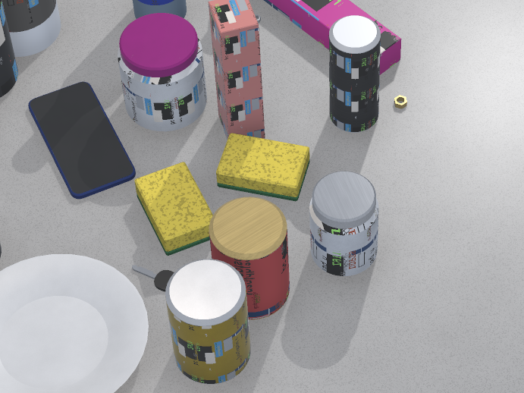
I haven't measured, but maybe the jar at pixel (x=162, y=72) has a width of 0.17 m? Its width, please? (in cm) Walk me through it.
Depth ≈ 170.2 cm
Opposite edges: (120, 78), (203, 66)
Apparent size = √((203 - 120)² + (78 - 66)²) = 84 px
Focal length ≈ 1620 px
Actual size = depth · apparent size / focal length = 170.2 · 84 / 1620 = 8.8 cm
